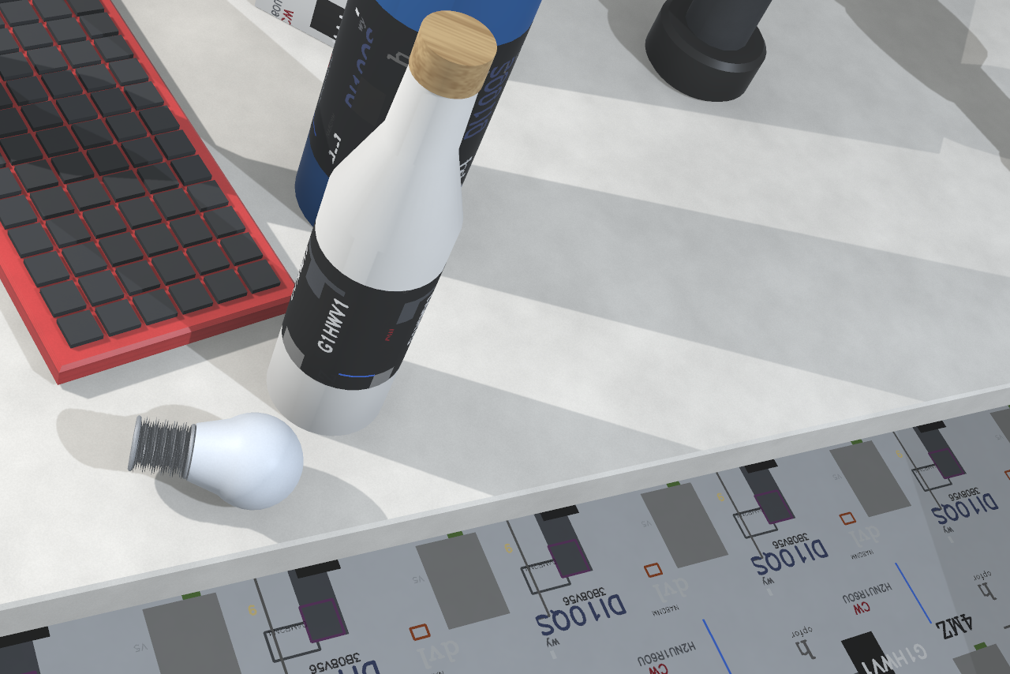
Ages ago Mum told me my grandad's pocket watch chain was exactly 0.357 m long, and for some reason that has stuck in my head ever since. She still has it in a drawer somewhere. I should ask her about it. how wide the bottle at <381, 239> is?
0.058 m

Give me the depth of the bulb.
0.593 m

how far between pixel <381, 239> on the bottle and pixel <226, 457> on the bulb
0.124 m

